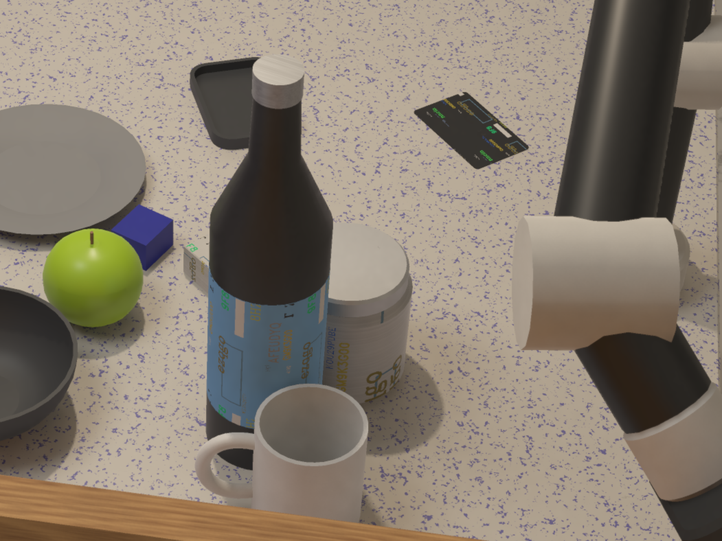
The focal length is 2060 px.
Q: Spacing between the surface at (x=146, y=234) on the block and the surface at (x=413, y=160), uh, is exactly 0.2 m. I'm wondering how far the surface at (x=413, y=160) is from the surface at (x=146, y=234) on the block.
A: 0.2 m.
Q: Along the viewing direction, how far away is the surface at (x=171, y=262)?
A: 1.26 m.
